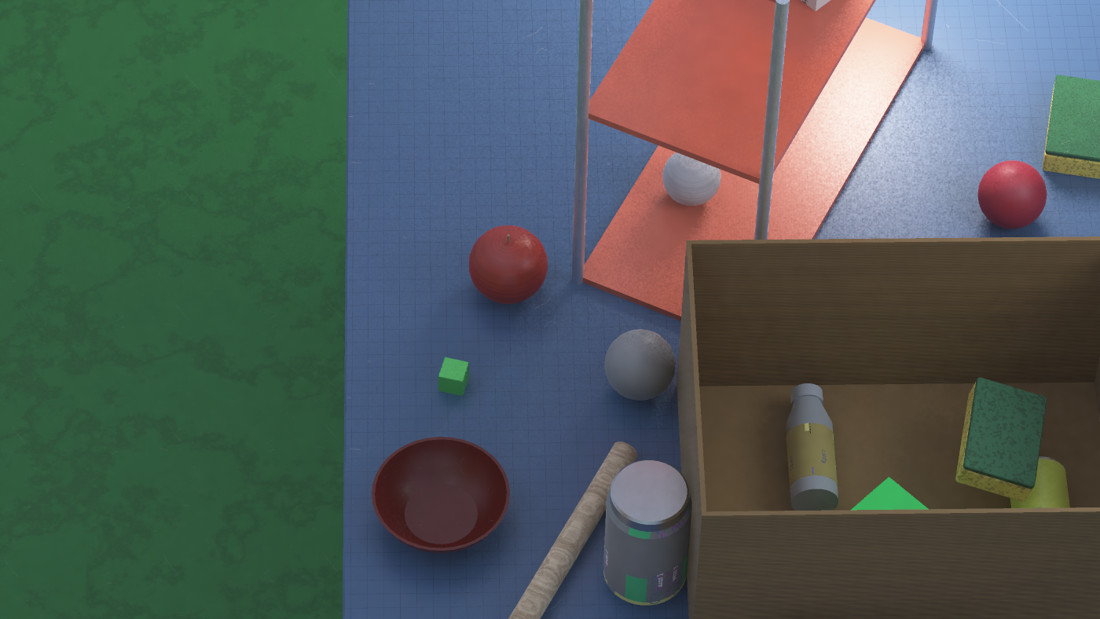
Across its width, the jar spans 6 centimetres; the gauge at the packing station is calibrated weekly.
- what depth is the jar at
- 273 centimetres
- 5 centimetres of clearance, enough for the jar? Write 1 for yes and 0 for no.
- 0
